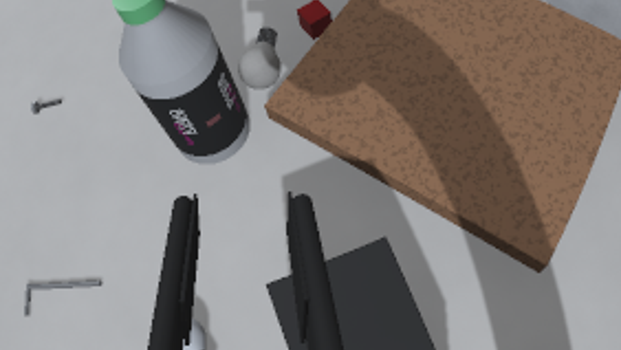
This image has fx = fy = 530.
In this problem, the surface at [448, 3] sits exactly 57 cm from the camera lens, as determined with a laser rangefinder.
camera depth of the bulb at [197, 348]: 45 cm.
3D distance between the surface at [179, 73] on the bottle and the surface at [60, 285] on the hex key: 27 cm.
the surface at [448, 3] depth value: 57 cm.
